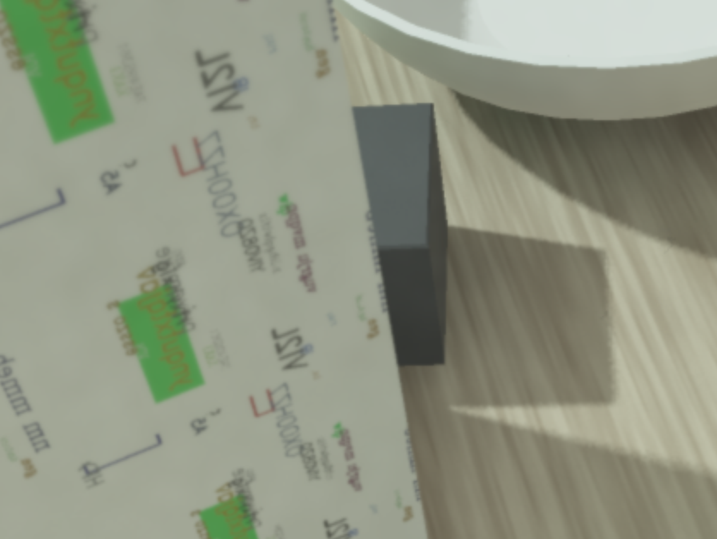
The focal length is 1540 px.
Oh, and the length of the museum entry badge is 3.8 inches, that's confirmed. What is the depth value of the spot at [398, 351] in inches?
13.4 inches
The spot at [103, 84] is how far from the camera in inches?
6.9 inches
